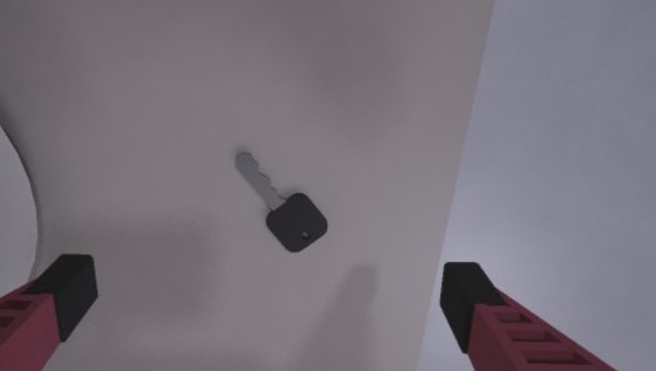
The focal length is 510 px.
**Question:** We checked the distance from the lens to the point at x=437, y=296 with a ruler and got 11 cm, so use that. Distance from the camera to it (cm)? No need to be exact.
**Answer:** 11 cm.

